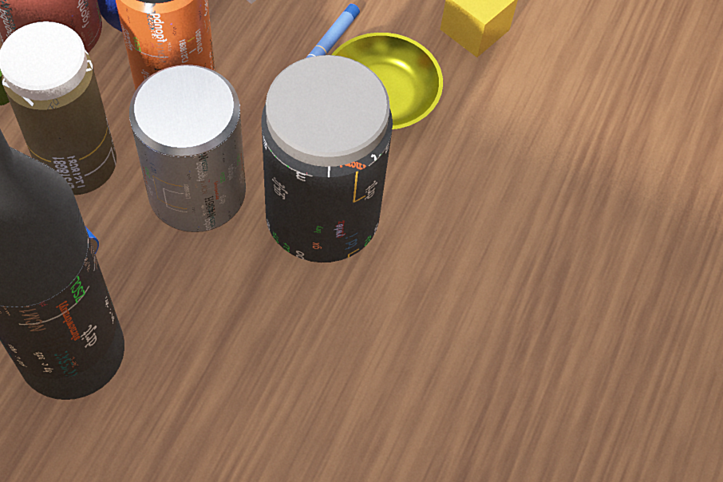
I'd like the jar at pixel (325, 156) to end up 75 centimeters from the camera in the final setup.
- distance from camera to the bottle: 55.8 centimeters
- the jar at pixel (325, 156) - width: 8 centimeters
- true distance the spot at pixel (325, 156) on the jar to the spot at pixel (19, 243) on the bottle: 19.9 centimeters
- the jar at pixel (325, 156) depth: 65.7 centimeters
